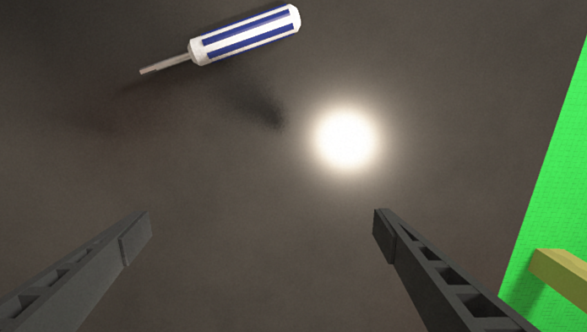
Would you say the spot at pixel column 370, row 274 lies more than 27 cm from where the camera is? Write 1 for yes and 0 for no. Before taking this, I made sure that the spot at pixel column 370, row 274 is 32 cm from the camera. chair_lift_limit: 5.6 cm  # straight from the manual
1
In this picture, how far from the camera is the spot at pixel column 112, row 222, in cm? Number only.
27.3
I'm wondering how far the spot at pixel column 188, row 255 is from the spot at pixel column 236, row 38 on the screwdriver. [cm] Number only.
21.3
